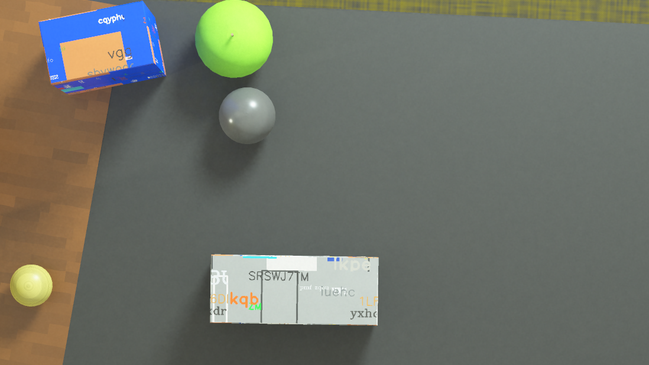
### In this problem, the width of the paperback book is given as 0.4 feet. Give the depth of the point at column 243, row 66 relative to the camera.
about 7.4 feet

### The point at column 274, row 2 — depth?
about 10.1 feet

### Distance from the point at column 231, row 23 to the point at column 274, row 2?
about 2.7 feet

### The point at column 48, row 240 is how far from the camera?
about 7.6 feet

